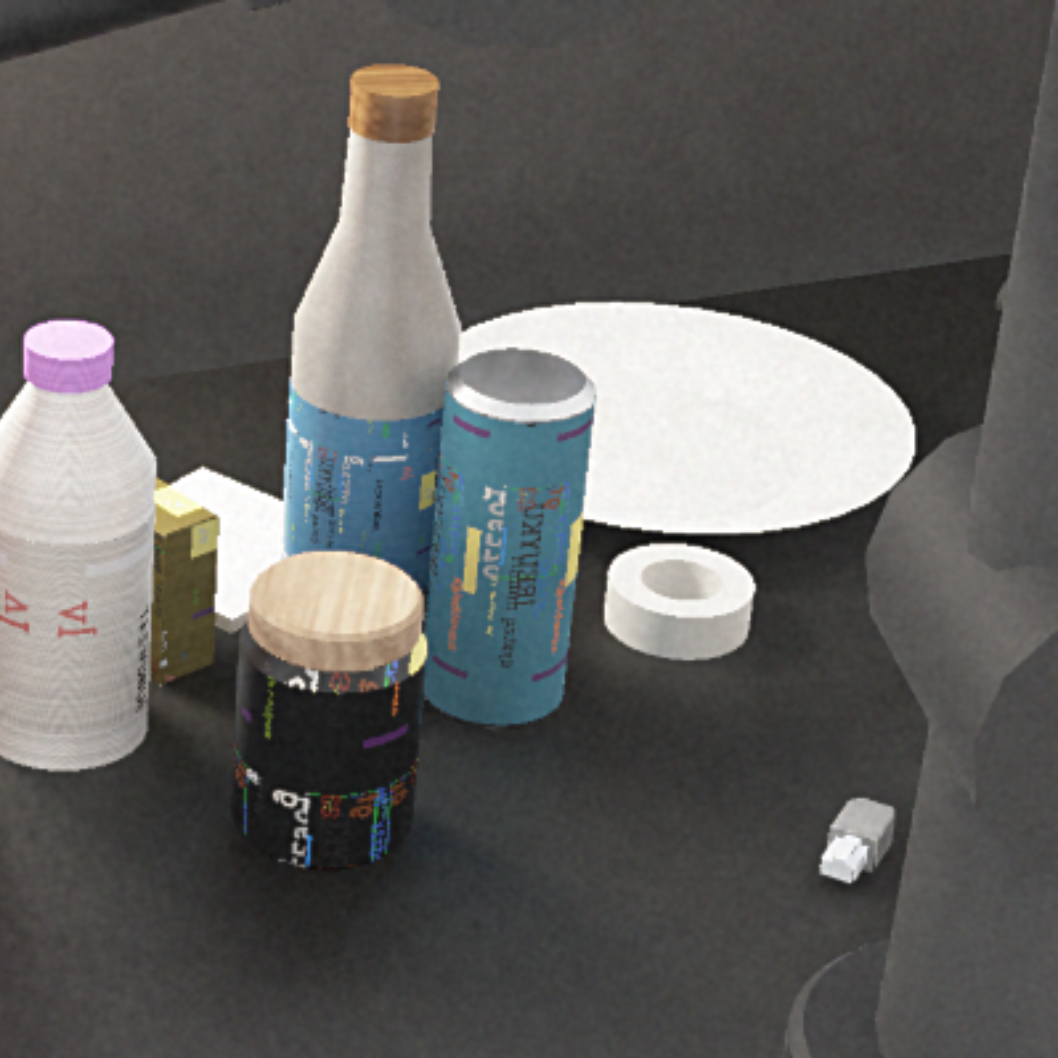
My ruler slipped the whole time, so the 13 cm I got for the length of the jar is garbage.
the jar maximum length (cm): 10.8
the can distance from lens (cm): 112.9
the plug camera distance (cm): 110.1
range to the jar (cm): 105.5
